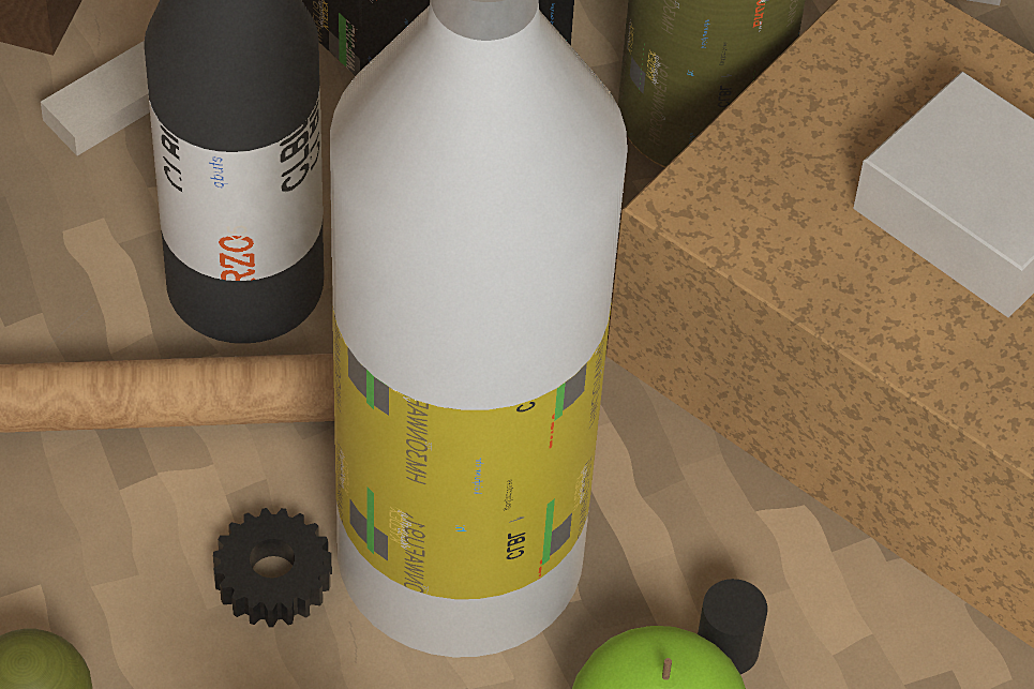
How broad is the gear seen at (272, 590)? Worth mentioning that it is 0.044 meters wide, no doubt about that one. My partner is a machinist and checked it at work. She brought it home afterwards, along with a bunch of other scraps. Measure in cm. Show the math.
True size = 4.4 cm (from the question)
No estimate is needed, so the answer is 4.4 cm.
